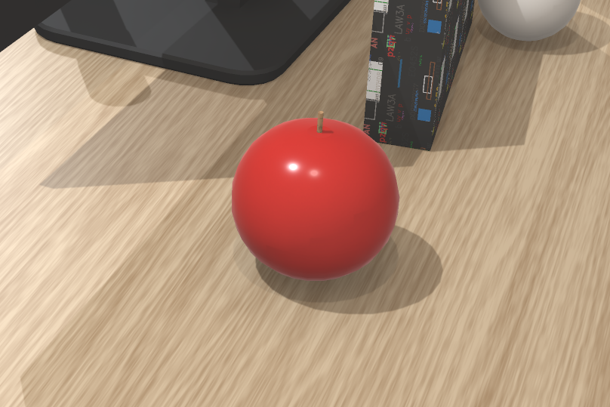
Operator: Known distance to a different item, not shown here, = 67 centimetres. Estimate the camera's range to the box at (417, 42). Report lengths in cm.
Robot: Measured from the camera, the box at (417, 42) is 72.4 centimetres away.
